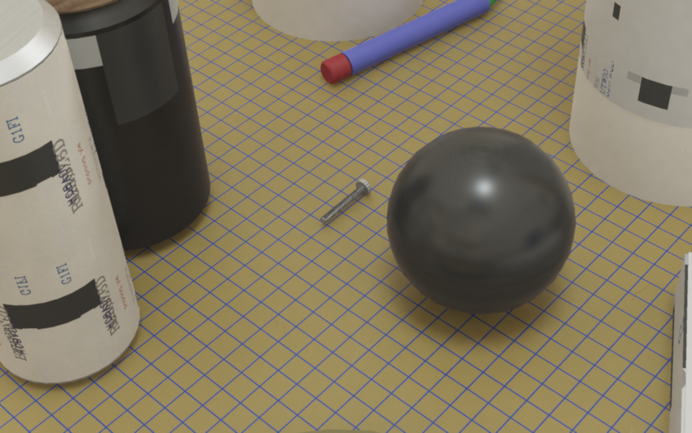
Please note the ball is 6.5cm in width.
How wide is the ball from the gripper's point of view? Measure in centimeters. 6.5 cm
